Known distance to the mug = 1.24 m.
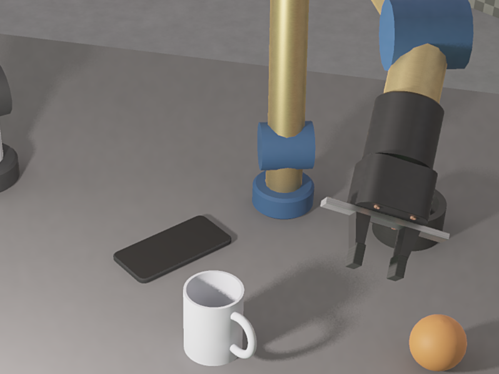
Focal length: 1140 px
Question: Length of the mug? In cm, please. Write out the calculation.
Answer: Distance from the camera = 124.0 cm (as stated)
Edge pixels: (202, 271), (225, 363)
Size in the image = sqrt((225 - 202)^2 + (363 - 271)^2) = 95 px
Real size = distance from the camera * size in the image / focal length = 124.0 * 95 / 1140 = 10.3 cm
